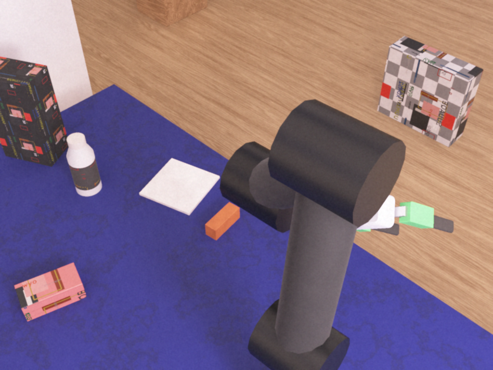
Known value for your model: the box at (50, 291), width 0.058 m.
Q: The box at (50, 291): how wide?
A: 0.058 m
